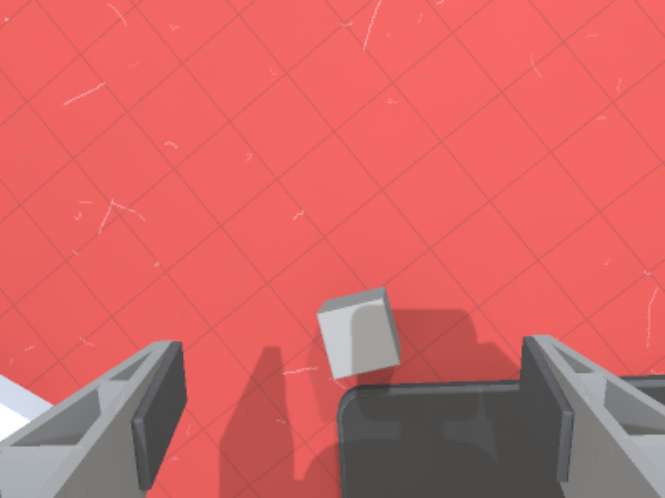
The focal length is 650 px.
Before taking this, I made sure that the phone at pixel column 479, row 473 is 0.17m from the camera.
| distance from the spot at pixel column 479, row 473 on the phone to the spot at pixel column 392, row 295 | 0.05m |
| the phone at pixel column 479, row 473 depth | 0.17m |
